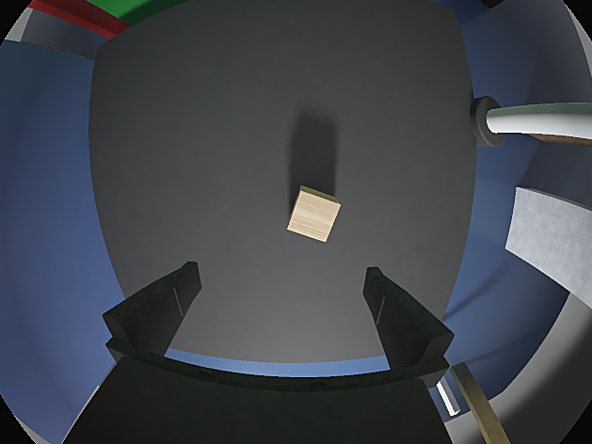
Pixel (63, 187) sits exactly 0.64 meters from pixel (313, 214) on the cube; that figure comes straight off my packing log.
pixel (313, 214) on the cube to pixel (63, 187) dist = 0.64 meters.
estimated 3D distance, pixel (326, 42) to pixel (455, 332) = 2.394 meters.
